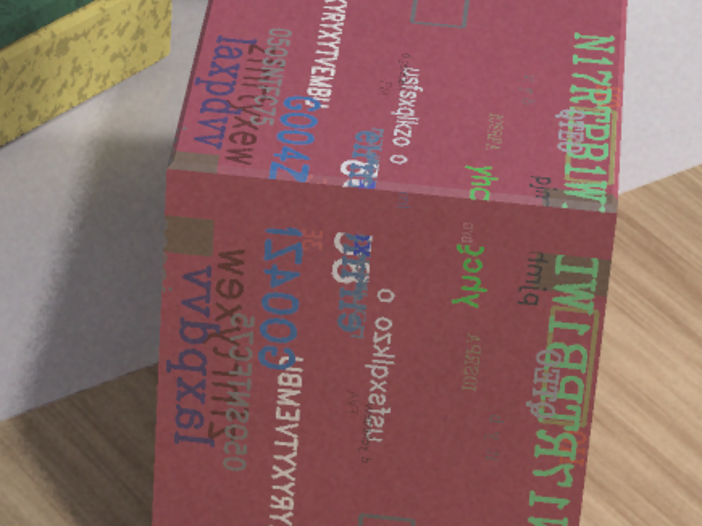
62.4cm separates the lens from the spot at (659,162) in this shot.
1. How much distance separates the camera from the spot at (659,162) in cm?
No need to estimate: it's 62.4cm.
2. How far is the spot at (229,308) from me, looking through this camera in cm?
The camera is 48.2cm from the spot at (229,308).
